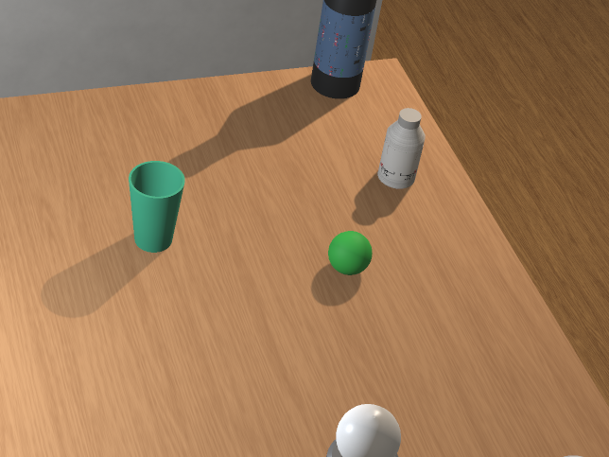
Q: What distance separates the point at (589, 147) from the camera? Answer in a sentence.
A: The point at (589, 147) has a depth from the camera of 324 cm.
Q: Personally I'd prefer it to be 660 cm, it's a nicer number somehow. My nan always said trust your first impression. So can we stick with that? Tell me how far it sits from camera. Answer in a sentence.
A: Seen from the camera, the point at (589, 147) lies at a depth of 324 cm.
